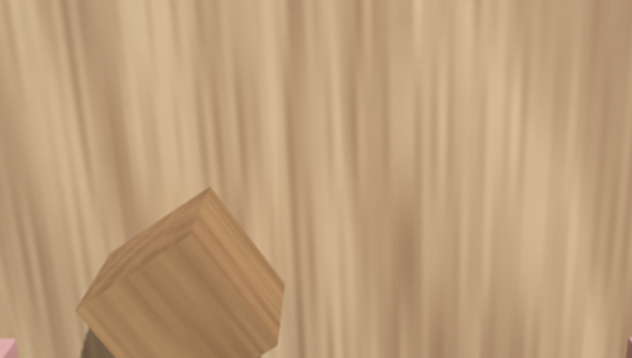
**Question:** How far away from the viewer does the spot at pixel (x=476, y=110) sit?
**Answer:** 7.6 inches.

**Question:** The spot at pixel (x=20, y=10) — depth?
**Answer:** 7.4 inches.

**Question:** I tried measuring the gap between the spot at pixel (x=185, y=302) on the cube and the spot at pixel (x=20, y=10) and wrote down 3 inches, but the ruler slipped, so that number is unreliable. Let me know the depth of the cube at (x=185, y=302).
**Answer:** 7 inches.

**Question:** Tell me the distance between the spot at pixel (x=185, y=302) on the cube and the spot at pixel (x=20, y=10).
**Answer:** 2.9 inches.

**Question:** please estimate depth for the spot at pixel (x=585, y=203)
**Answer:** 7.9 inches.

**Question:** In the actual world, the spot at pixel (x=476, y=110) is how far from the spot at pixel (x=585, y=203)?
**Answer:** 1.4 inches.

